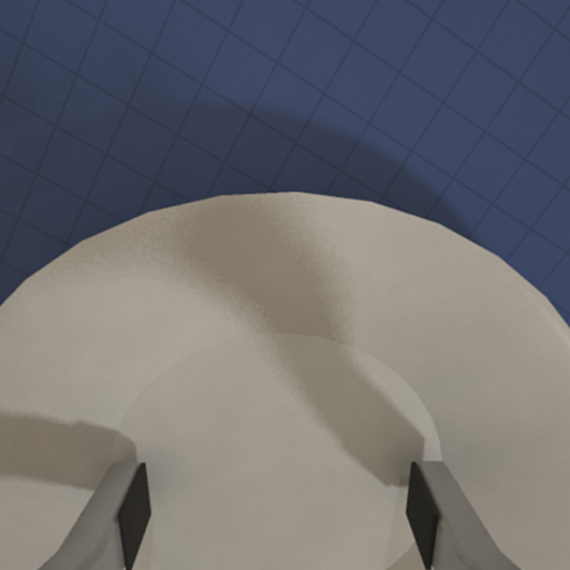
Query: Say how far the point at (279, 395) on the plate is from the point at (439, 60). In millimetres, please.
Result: 94 mm
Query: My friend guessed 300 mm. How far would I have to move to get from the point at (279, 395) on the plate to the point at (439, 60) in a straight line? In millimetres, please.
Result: 94 mm
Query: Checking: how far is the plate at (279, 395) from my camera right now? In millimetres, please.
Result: 118 mm
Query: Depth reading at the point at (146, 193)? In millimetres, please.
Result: 104 mm
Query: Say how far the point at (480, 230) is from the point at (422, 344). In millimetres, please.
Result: 33 mm
